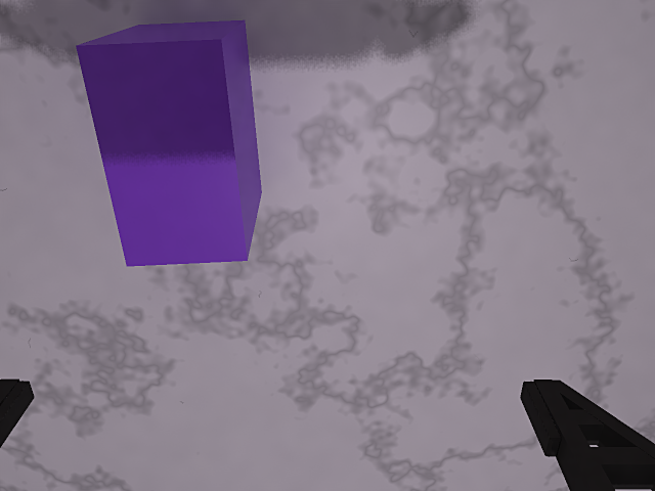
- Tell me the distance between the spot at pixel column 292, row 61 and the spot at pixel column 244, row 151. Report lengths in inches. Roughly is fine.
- 2 inches
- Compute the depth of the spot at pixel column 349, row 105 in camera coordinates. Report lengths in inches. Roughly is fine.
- 8 inches
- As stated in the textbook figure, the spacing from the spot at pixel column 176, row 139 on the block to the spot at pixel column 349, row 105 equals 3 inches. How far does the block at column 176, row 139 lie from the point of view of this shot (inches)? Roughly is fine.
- 6 inches
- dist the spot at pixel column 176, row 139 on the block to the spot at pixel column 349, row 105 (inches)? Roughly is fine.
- 3 inches
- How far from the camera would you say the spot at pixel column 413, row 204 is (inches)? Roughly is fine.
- 9 inches
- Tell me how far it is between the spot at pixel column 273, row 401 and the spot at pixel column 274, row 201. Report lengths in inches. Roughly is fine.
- 4 inches
